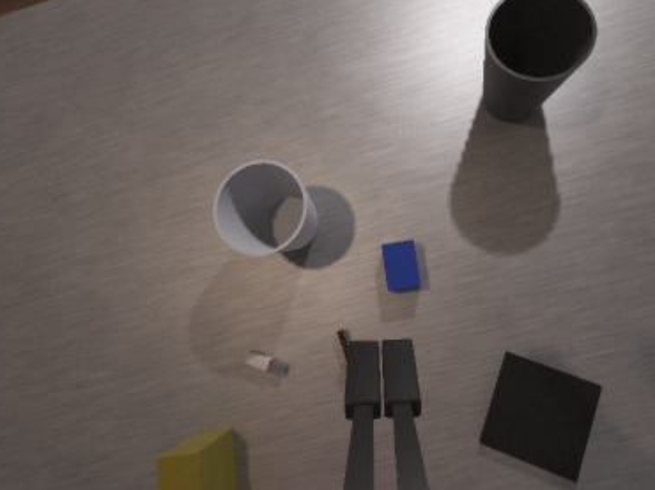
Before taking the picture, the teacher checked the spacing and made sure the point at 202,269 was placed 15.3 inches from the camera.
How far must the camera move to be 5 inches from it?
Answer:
10.3 inches
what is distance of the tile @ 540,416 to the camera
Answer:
11.7 inches
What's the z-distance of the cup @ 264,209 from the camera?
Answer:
14.5 inches
